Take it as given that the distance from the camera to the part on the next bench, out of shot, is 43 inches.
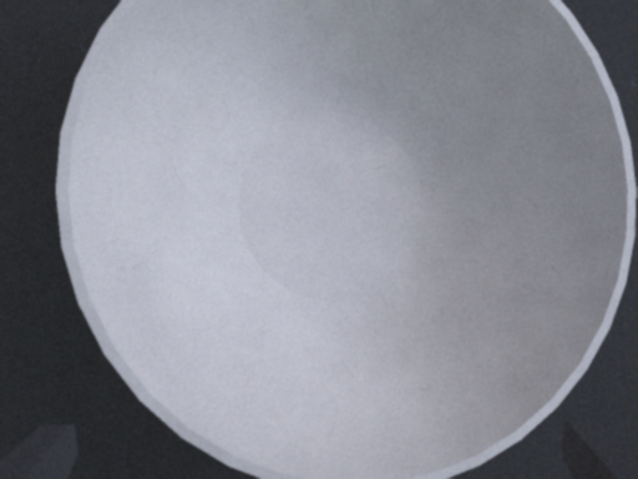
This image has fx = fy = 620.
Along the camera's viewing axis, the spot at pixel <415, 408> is 8 inches out.
